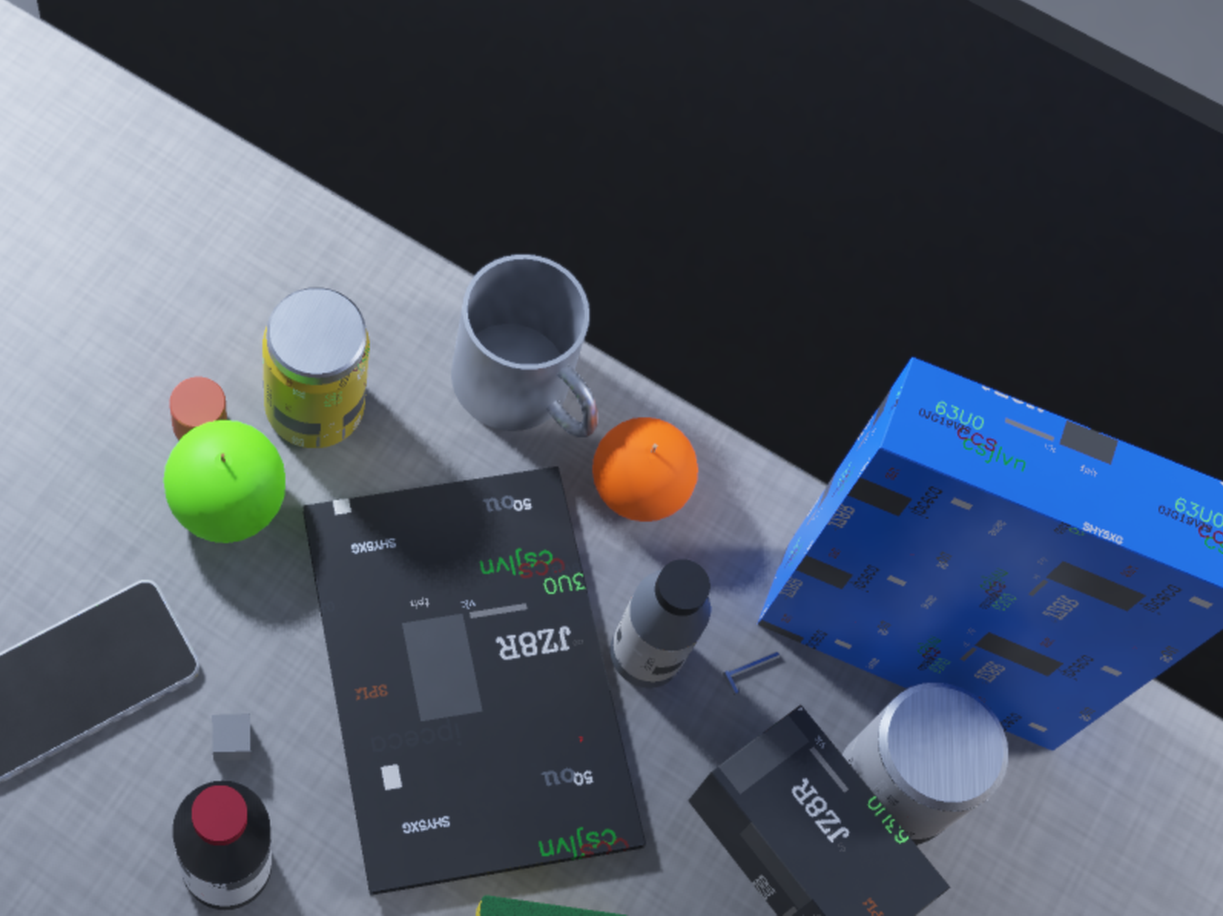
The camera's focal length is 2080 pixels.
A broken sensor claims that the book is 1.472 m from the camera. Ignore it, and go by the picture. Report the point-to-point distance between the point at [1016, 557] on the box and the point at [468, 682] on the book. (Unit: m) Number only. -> 0.356
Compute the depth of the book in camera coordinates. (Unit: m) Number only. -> 1.292
